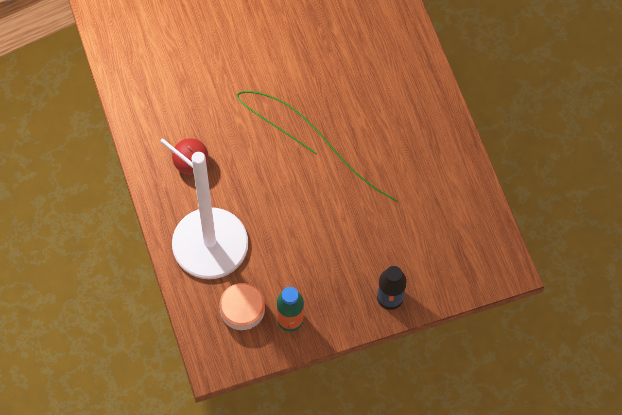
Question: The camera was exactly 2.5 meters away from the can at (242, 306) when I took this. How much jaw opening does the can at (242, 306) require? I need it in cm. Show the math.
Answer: Distance from the camera ≈ 250.0 cm (from the question)
Endpoints: (219, 306), (264, 306)
Span in the image = 264 - 219 = 45 px
Focal length ≈ 1550 px
Real span = distance from the camera · span in the image / focal length = 250.0 · 45 / 1550 = 7.3 cm
